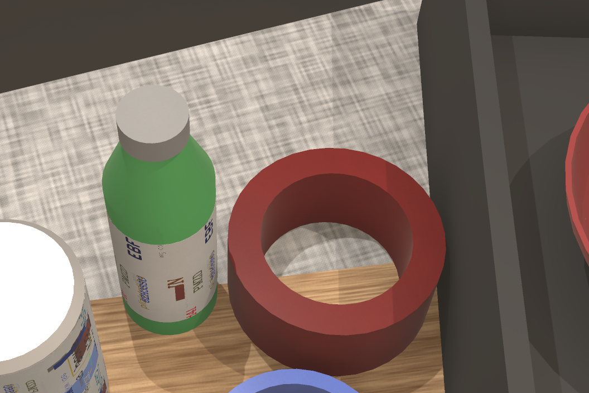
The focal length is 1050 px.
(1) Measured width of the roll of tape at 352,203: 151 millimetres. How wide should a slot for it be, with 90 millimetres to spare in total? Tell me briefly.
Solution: It works out to 241 millimetres.
